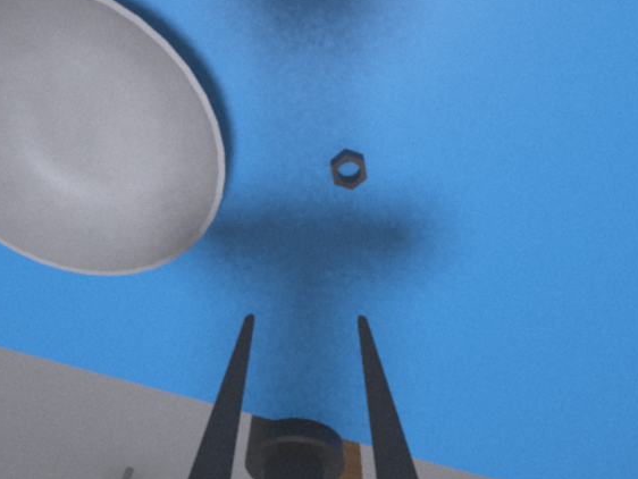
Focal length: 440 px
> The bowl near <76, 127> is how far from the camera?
around 23.8 cm
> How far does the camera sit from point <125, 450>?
around 191.7 cm
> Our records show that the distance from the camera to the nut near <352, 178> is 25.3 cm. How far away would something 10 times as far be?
253 cm
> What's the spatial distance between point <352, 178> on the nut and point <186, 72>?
around 10.8 cm
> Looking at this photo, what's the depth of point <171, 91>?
around 22 cm
